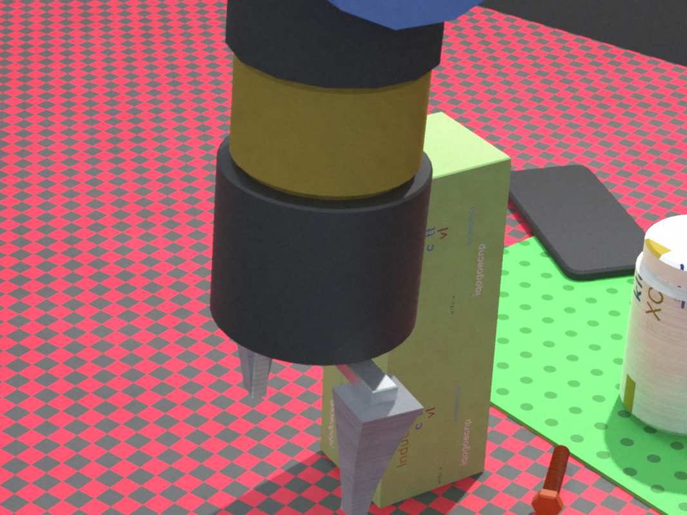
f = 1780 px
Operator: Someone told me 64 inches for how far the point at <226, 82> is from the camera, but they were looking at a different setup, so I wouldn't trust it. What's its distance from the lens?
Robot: about 60.1 inches
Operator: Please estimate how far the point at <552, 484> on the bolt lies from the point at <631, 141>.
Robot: about 19.6 inches
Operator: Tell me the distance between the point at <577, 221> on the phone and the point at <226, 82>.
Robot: about 14.7 inches
